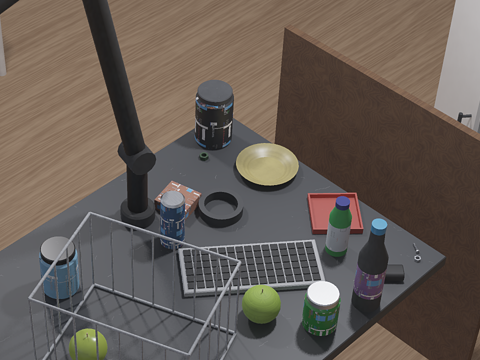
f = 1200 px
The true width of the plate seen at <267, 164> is 14 cm.
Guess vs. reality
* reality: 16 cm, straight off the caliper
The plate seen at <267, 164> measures 16 cm across.
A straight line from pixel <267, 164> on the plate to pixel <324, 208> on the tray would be 21 cm long.
